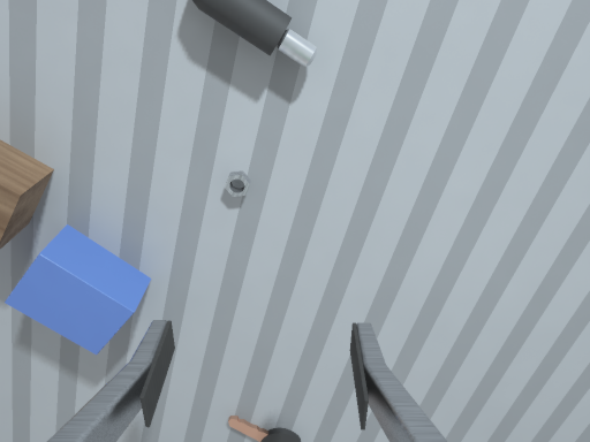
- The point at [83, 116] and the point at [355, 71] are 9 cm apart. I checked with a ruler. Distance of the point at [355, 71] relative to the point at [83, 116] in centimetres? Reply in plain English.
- From what you told me, 9 cm.
